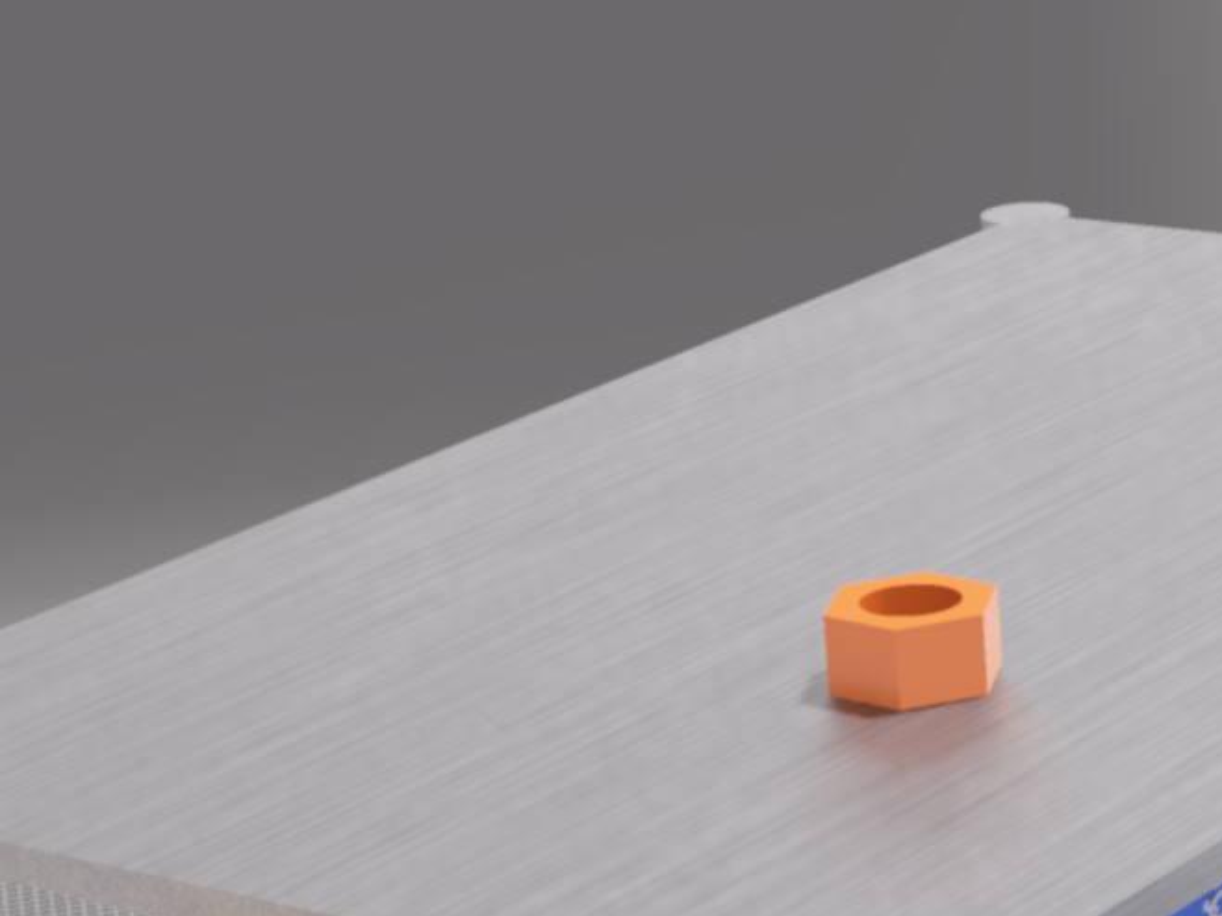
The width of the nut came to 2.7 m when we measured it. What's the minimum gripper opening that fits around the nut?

It looks closer to 2.7 cm, so I'd double-check that 2.7 m.

